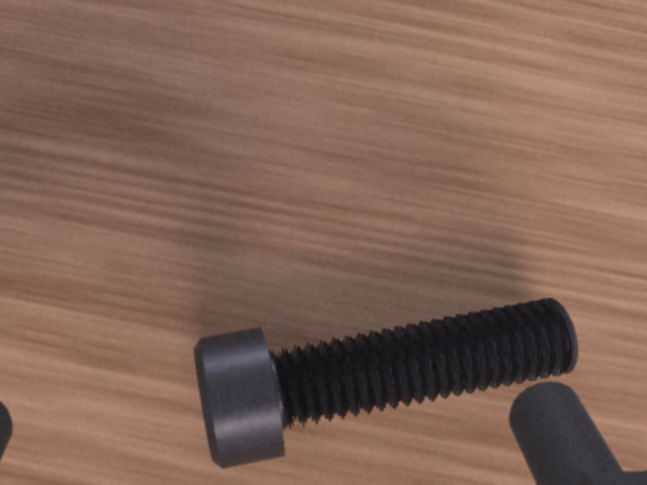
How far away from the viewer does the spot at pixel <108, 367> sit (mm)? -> about 194 mm
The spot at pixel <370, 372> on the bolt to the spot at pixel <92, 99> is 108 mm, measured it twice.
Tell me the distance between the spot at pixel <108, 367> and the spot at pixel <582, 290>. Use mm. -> about 127 mm
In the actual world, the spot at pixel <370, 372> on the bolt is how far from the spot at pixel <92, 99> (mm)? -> 108 mm
